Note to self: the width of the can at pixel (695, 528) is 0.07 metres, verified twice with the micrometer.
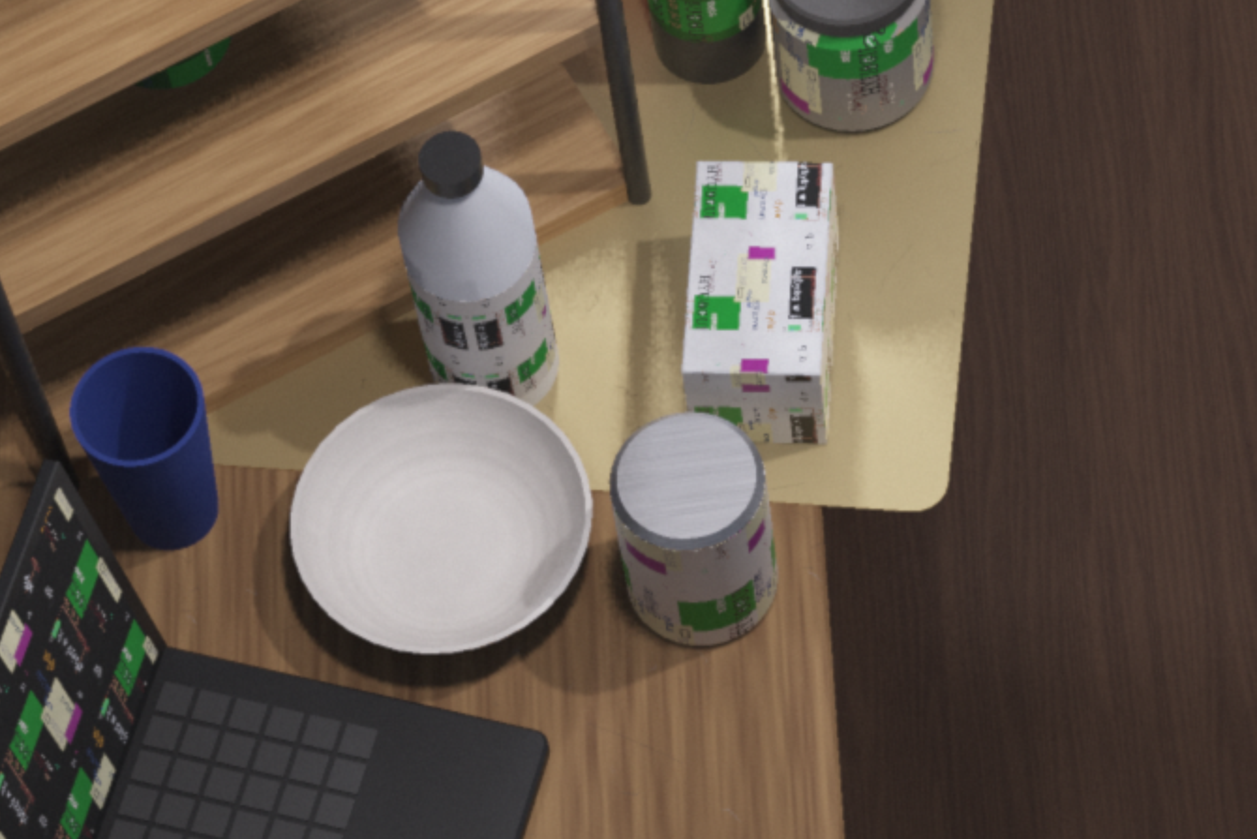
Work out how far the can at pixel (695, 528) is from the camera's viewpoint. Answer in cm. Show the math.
Physical size ≈ 7.0 cm (as stated)
Edges: (619, 543), (770, 515)
Apparent size = √((770 − 619)² + (543 − 515)²) = 154 px
Focal length ≈ 4750 px
Depth = focal length × physical size / apparent size = 4750 × 7.0 / 154 = 215.9 cm
